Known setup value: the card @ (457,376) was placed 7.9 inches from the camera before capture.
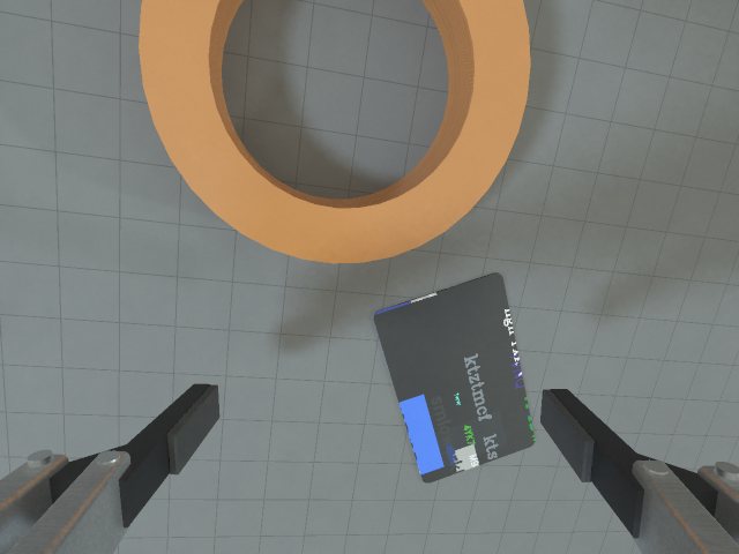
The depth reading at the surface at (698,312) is 8.4 inches.
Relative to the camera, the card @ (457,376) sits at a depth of 7.9 inches.
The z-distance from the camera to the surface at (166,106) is 5.2 inches.
